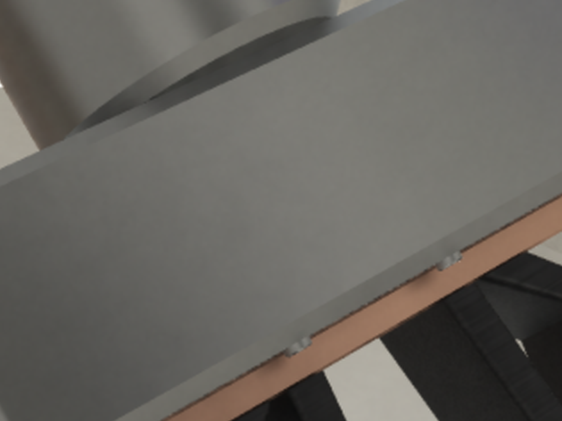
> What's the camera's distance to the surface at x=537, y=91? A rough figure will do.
12 inches
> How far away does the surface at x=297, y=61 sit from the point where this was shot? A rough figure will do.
11 inches
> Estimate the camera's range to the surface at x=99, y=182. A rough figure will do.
10 inches
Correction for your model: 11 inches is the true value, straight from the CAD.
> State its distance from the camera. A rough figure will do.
11 inches
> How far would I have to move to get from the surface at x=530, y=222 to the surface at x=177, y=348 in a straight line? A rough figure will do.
3 inches
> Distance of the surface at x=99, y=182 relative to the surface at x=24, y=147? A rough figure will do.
199 inches
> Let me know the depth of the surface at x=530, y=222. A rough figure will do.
13 inches
